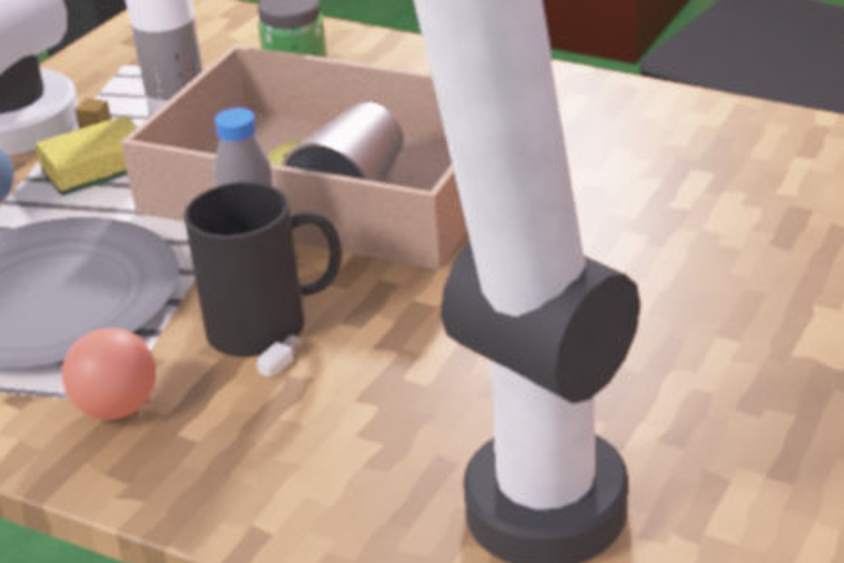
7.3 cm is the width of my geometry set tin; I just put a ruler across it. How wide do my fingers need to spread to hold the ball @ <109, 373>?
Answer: 6.3 cm
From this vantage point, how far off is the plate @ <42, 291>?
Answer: 121.2 cm
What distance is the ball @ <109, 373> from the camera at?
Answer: 104.2 cm
